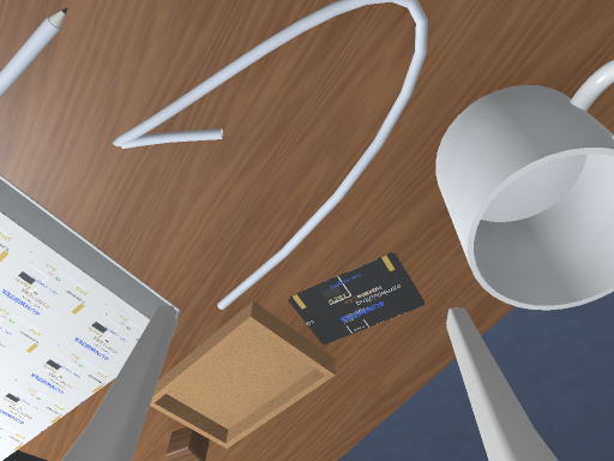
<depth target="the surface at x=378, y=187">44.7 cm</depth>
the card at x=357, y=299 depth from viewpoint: 51.5 cm
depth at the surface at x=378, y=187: 44.7 cm
